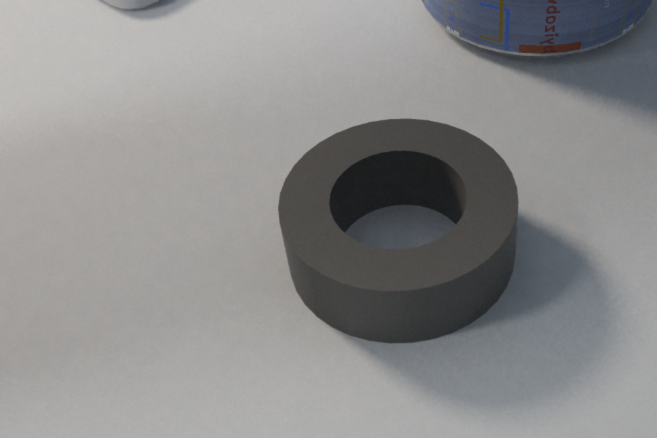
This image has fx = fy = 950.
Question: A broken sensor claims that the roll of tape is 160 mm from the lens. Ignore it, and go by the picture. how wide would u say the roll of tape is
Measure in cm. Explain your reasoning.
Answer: Depth ≈ 21.4 cm
Edges: (281, 230), (516, 230)
Span in the image = 516 − 281 = 235 px
Physical span = depth × span in the image ÷ focal length = 21.4 × 235 ÷ 950 = 5.3 cm
